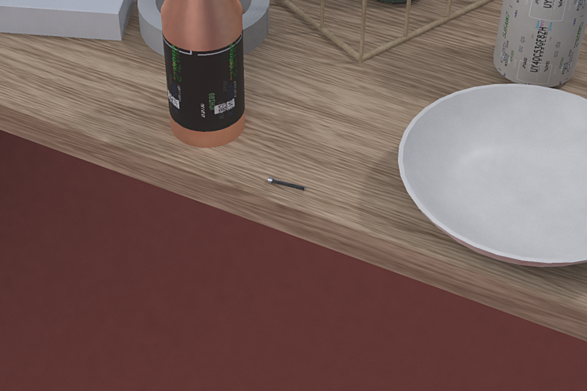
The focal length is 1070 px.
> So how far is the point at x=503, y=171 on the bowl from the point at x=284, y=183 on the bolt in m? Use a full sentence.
The Euclidean distance from the point at x=503, y=171 on the bowl to the point at x=284, y=183 on the bolt measures 0.151 m.
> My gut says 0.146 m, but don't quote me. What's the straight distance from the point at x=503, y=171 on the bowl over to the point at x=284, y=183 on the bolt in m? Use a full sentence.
The direct distance between the point at x=503, y=171 on the bowl and the point at x=284, y=183 on the bolt works out to 0.151 m.
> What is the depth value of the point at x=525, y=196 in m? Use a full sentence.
Seen from the camera, the point at x=525, y=196 lies at a depth of 0.719 m.
